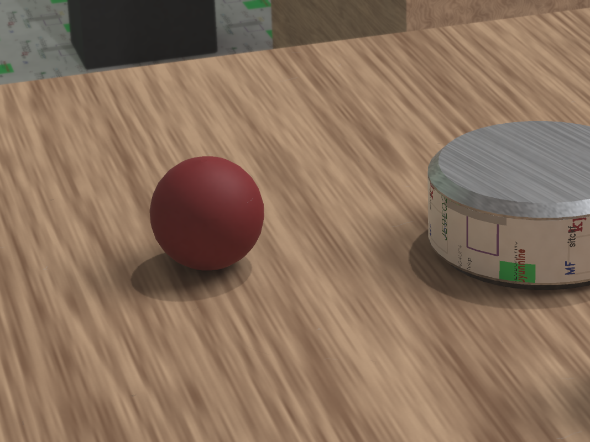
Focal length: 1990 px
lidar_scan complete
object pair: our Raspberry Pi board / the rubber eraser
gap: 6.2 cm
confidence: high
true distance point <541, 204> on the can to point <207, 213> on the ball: 12.1 cm
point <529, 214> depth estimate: 70.8 cm
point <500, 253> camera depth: 71.8 cm
